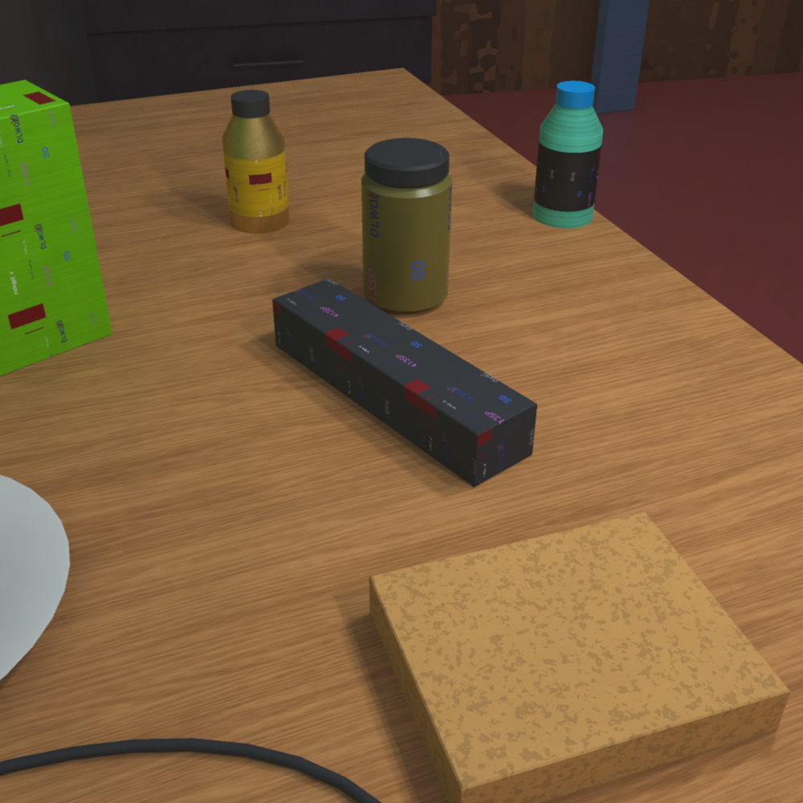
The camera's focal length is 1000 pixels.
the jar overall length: 12 cm
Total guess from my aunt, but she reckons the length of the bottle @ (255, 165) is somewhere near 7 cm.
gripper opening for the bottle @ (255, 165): 5 cm
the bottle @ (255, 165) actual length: 11 cm
